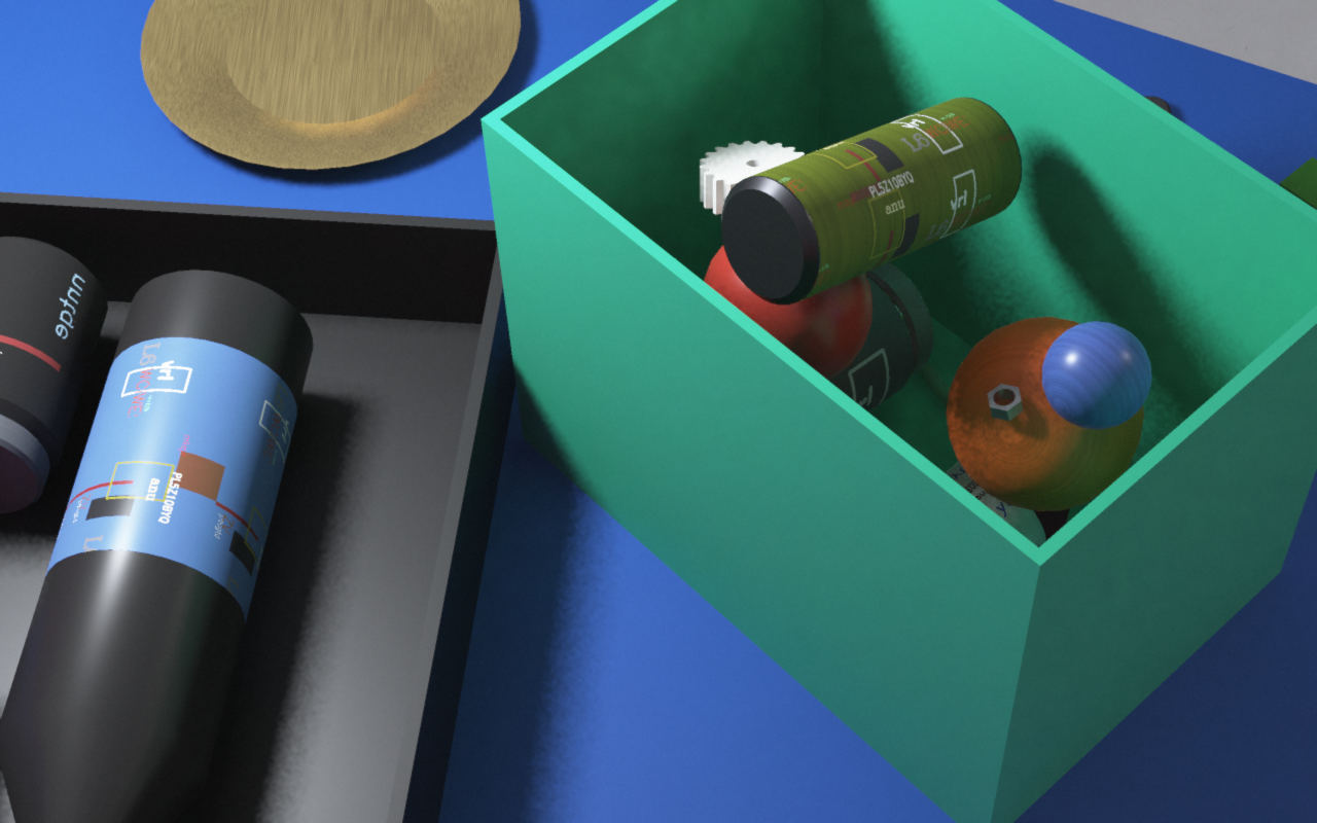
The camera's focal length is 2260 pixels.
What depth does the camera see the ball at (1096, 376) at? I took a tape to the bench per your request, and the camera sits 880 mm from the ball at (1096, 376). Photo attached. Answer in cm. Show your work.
Depth ≈ 88.0 cm, as given
So the depth is 88.0 cm.
